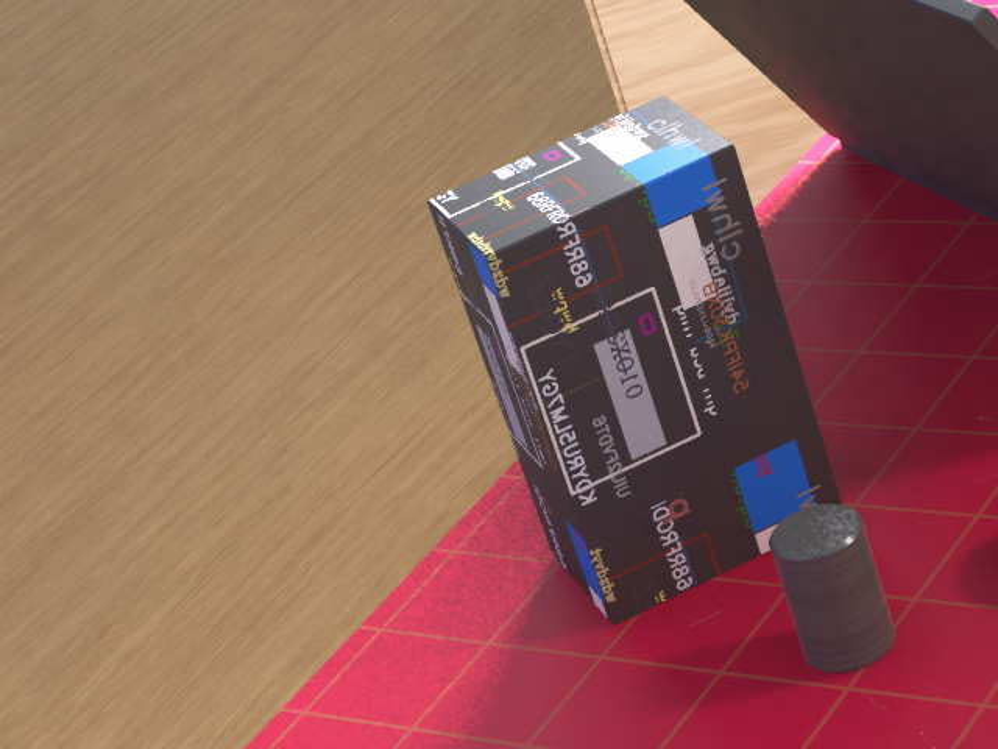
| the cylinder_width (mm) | 33 |
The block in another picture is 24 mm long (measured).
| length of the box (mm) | 177 |
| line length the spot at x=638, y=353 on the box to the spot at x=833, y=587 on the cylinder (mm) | 118 |
